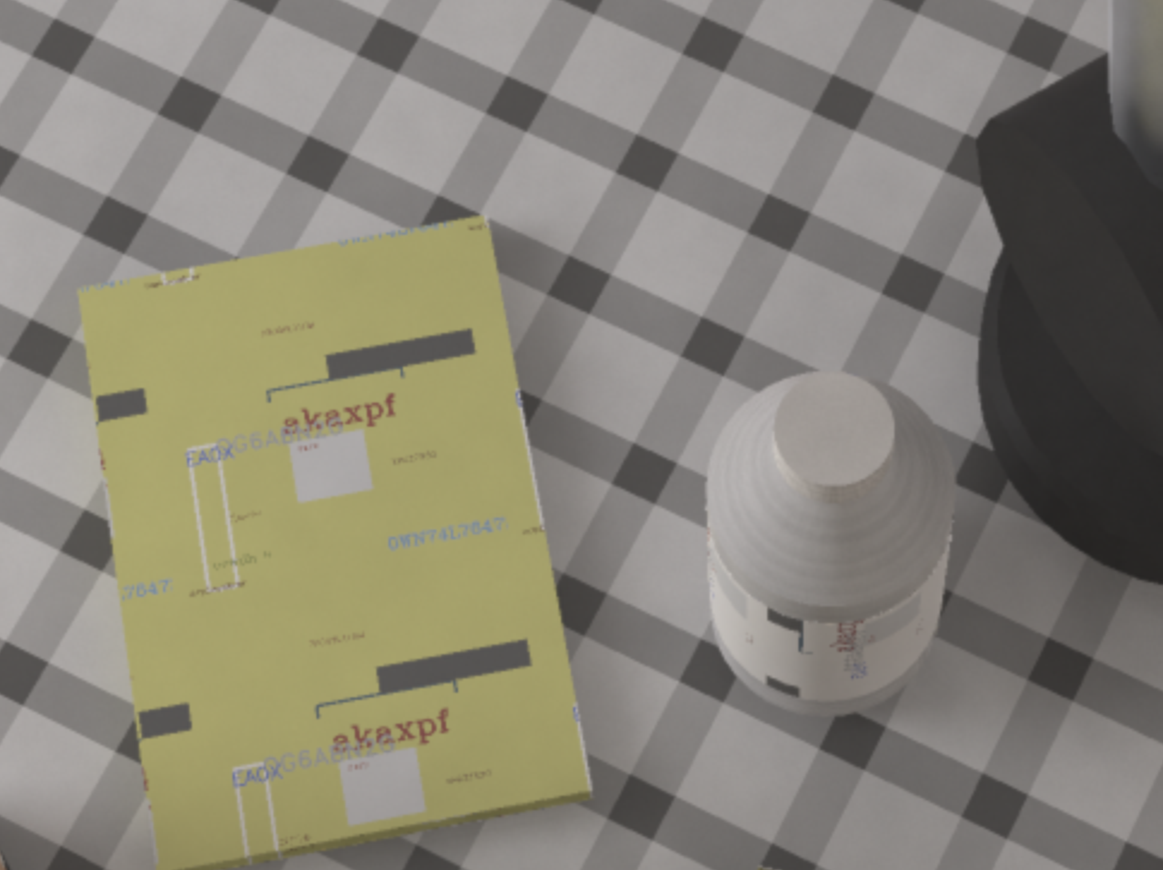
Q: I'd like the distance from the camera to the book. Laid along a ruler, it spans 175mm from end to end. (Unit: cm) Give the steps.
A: Physical size ≈ 17.5 cm (your figure)
Edge pixels: (269, 255), (376, 840)
Size in pixels = √((376 - 269)² + (840 - 255)²) = 595 px
Focal length ≈ 3960 px
Distance = focal length · physical size / size in pixels = 3960 · 17.5 / 595 = 116.5 cm
